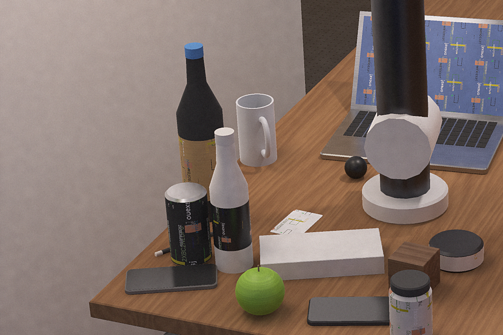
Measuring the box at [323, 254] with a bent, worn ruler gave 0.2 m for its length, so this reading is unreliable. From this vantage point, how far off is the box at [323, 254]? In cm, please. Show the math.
Physical size: about 19.0 cm
Opposite edges: (260, 258), (382, 250)
Apparent size = sqrt((382 - 260)^2 + (258 - 250)^2) = 122 px
Focal length: about 1560 px
Depth = focal length * physical size / apparent size = 1560 * 19.0 / 122 = 243.0 cm
